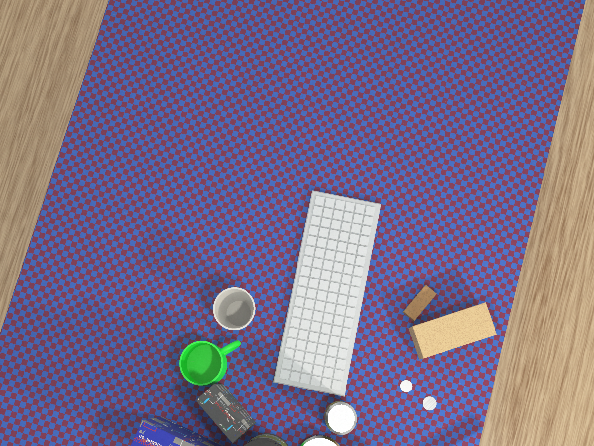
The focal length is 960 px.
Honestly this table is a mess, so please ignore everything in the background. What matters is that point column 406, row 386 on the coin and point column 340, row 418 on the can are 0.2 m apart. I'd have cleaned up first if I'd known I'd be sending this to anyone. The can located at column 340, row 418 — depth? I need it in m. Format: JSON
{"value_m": 1.7}
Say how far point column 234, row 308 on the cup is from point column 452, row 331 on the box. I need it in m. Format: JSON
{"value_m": 0.42}
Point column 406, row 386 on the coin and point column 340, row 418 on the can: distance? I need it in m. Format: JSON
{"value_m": 0.2}
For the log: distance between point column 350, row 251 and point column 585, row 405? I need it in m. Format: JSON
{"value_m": 1.1}
